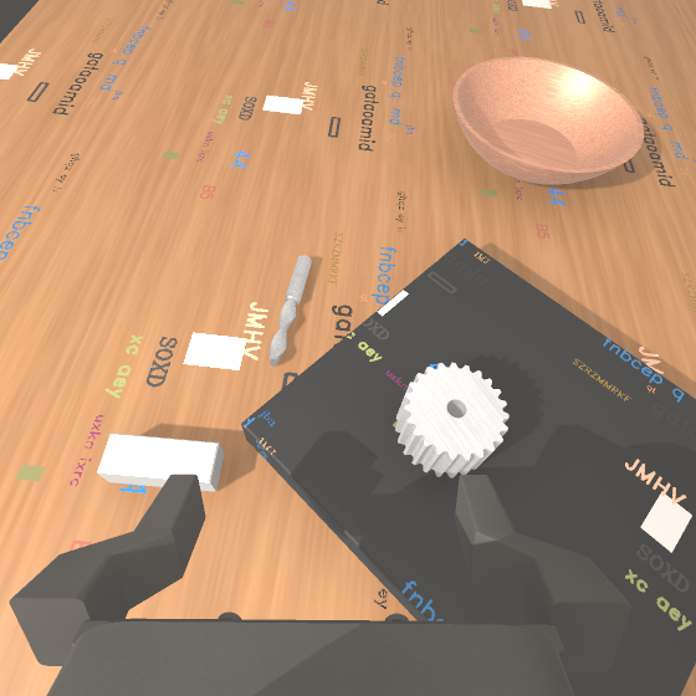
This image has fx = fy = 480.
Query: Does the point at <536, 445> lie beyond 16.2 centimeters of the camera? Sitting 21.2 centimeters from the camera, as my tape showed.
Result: yes
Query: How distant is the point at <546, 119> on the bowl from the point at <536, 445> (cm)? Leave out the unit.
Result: 27.7
